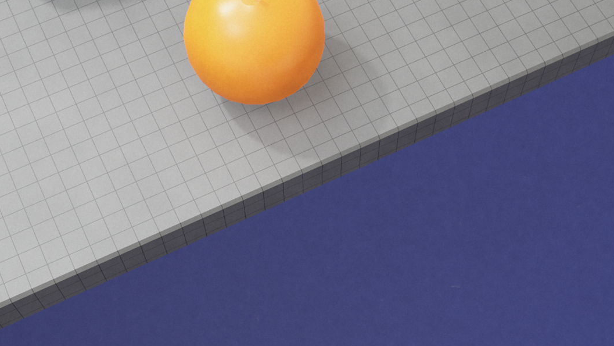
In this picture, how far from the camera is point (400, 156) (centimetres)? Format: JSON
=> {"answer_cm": 147.1}
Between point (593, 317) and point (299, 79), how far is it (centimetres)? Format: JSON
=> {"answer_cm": 88.8}
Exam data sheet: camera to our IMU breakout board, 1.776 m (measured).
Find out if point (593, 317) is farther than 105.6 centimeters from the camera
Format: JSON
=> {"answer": true}
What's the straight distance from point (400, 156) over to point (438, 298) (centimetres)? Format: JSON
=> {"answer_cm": 20.5}
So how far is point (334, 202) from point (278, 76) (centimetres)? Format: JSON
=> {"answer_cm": 86.8}
